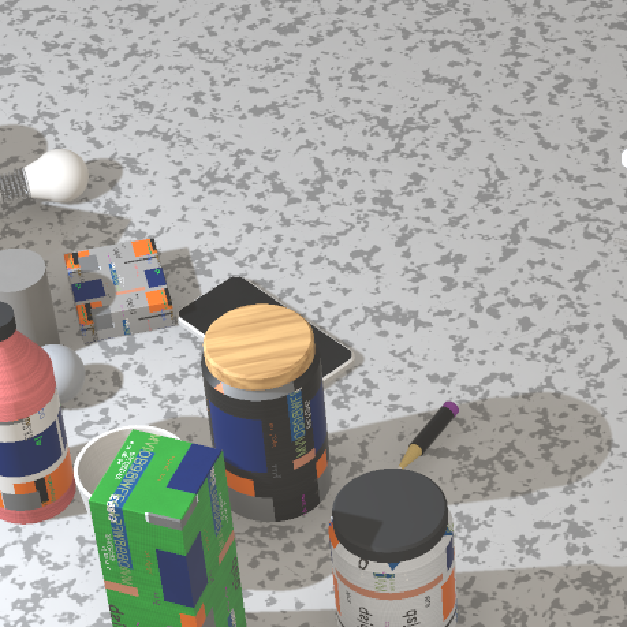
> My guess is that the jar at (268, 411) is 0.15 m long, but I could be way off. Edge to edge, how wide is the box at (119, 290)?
0.07 m.
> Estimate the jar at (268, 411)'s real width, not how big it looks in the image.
0.08 m.
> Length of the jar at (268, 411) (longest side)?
0.17 m.
